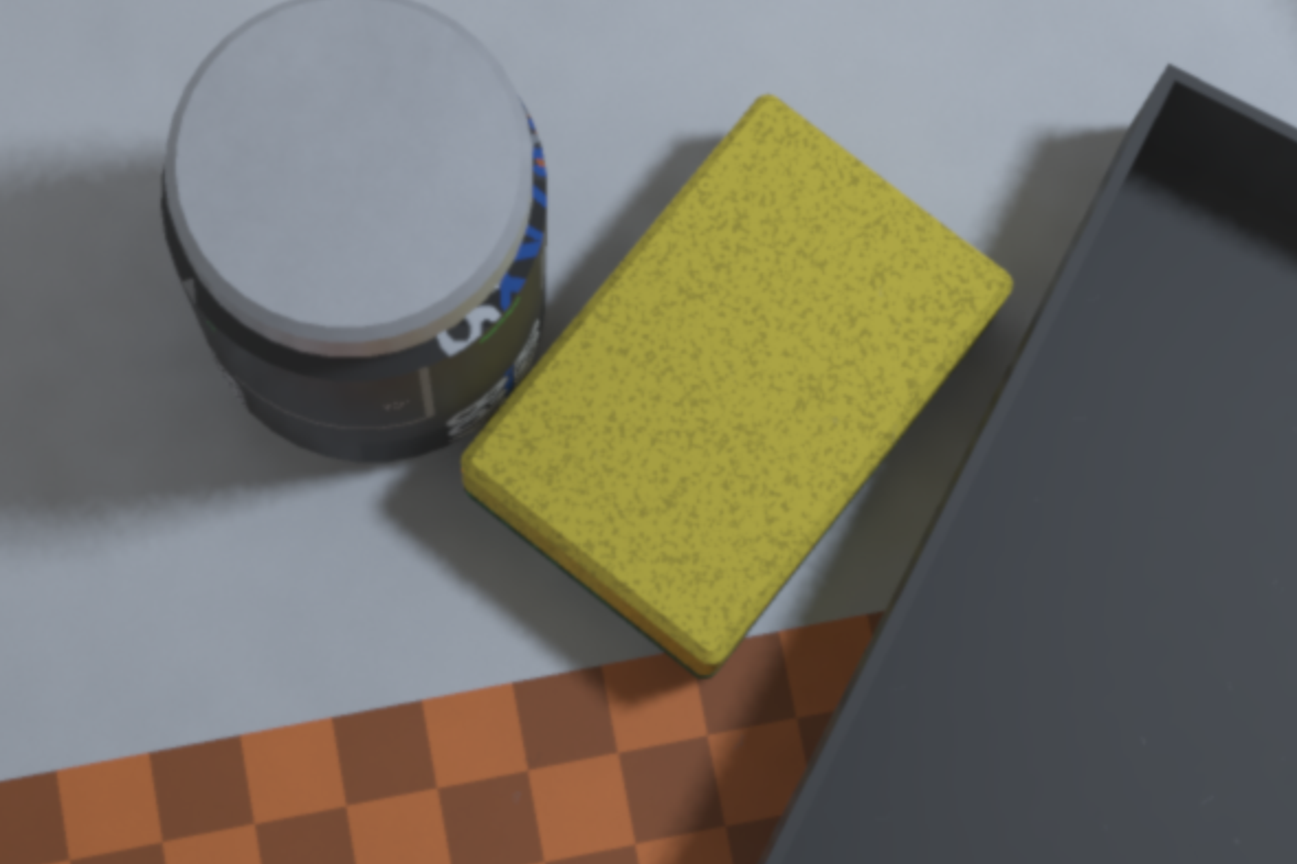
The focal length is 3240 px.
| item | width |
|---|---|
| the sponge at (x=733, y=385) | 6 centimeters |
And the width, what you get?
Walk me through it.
Physical size = 6.0 cm (given)
Answer: 6.0 cm
